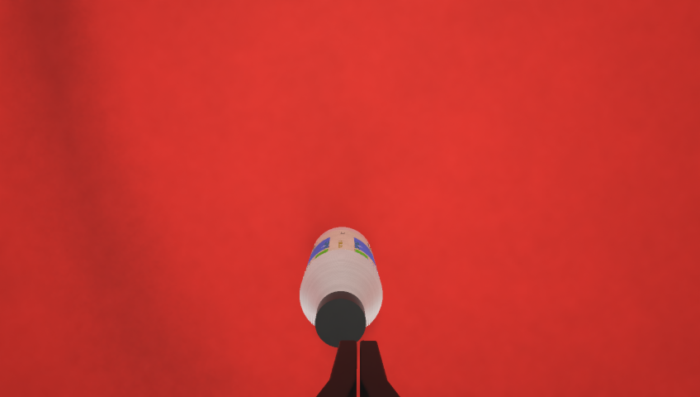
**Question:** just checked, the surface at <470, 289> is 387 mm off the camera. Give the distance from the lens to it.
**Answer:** It's 387 mm away.

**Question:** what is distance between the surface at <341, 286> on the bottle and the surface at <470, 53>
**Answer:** I get 250 mm.

